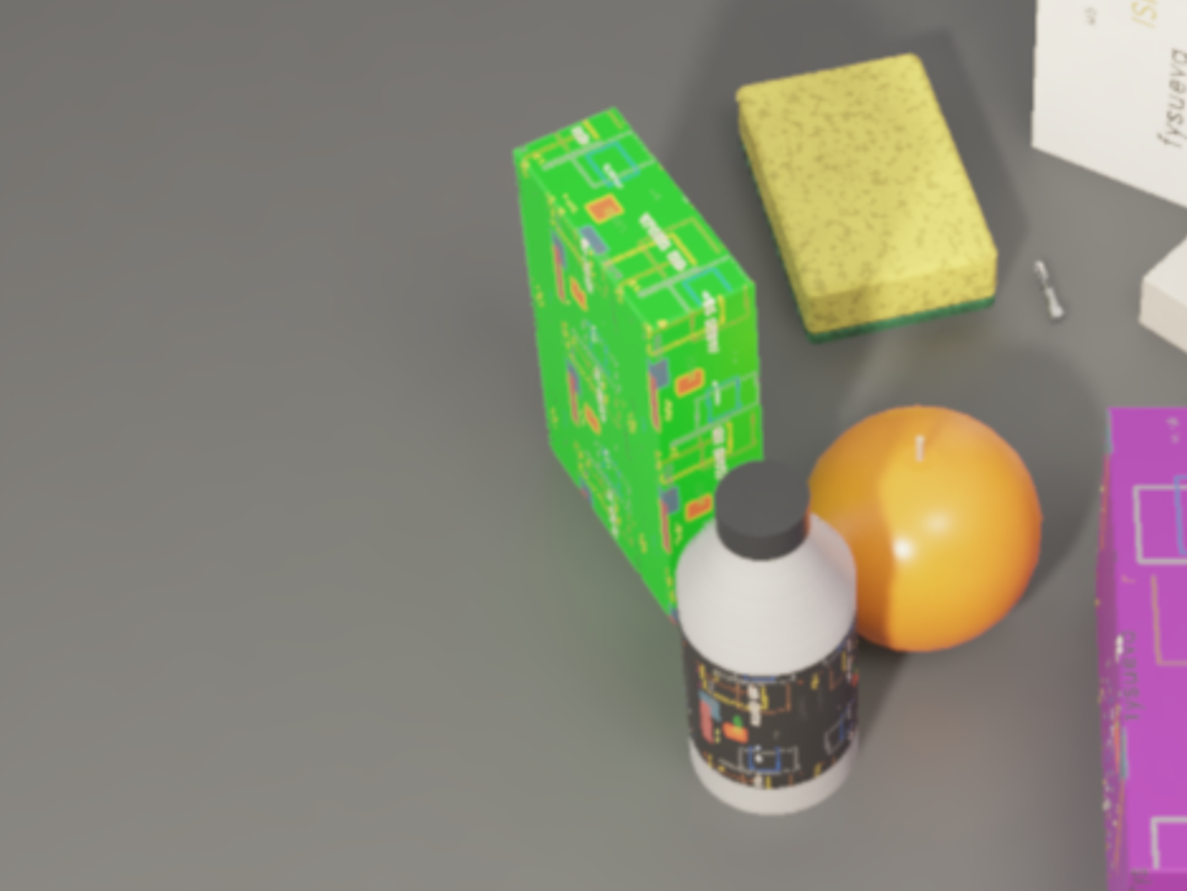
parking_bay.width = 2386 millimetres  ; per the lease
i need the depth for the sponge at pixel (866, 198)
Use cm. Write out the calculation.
Physical span ≈ 7.7 cm
Edge pixels: (770, 229), (959, 166)
Span in pixels = √((959 - 770)² + (229 - 166)²) = 199 px
Focal length ≈ 3290 px
Distance = focal length × physical span / span in pixels = 3290 × 7.7 / 199 = 127.3 cm
